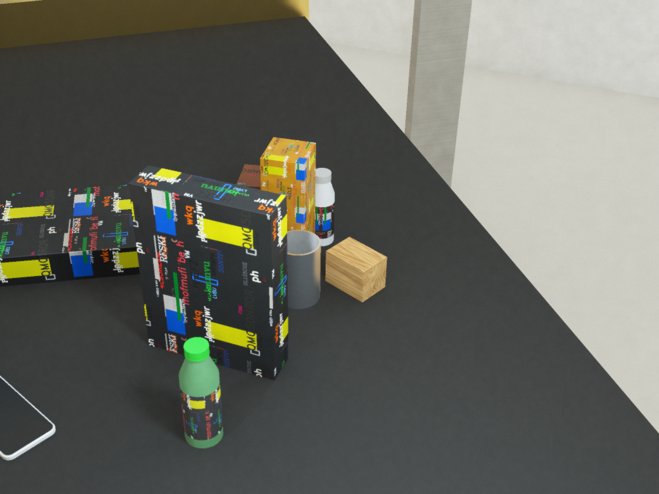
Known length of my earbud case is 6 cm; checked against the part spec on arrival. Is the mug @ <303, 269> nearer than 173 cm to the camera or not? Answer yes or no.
yes
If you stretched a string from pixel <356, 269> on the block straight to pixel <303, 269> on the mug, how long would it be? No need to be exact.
9 cm
